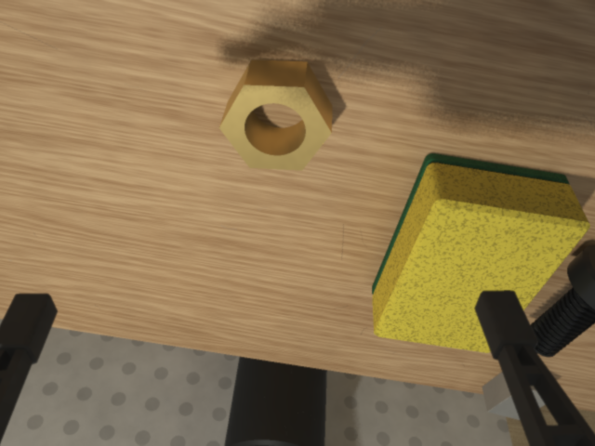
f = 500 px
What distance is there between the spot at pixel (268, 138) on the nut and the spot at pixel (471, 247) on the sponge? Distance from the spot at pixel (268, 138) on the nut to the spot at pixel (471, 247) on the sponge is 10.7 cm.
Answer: 10.7 cm
